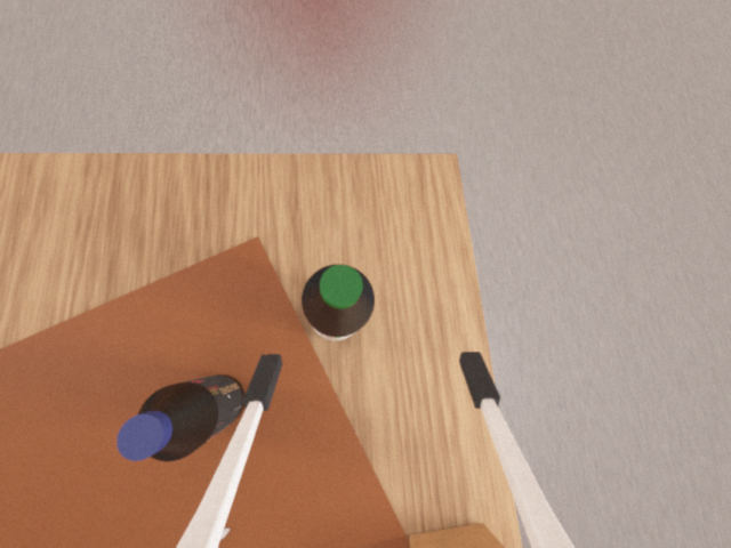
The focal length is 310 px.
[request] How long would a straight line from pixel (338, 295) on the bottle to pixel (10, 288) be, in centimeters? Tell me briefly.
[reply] Roughly 44.6 cm in a straight line.
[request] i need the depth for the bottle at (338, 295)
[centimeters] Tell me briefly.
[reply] About 21.5 cm from the camera.
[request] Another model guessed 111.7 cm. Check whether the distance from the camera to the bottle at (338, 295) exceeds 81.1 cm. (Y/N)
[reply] N
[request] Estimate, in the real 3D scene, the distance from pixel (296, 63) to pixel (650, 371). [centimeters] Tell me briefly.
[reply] Estimated: 193.8 cm.
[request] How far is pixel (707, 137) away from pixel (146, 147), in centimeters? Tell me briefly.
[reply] The distance is about 257.7 cm.
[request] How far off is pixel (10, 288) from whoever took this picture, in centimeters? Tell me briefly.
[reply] Approximately 37.8 cm.
